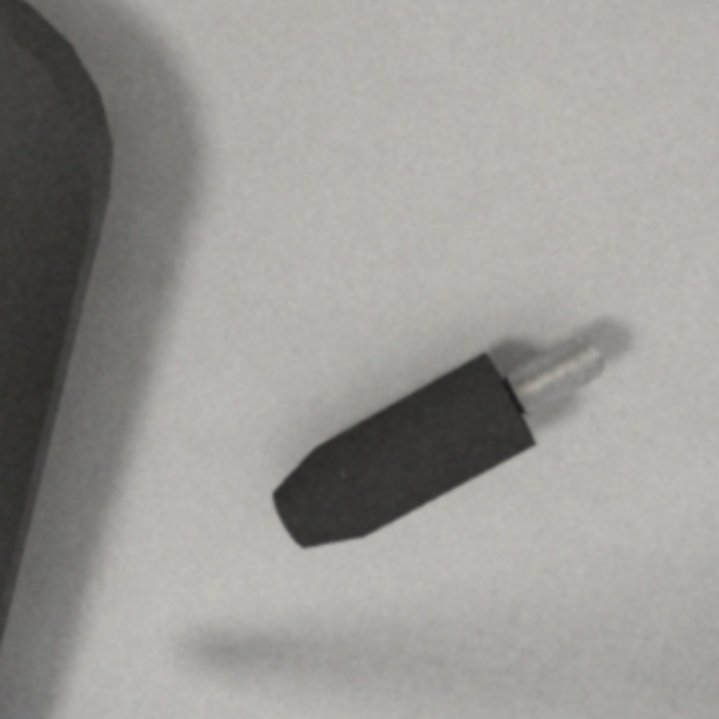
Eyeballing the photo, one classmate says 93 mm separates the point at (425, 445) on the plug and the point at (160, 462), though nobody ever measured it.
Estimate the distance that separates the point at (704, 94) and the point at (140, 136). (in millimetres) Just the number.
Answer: 60
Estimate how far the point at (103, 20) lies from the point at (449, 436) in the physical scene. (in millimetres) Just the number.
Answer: 55
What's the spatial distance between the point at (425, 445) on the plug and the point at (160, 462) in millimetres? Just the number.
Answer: 34
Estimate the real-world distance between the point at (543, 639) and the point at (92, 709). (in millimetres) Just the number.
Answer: 63
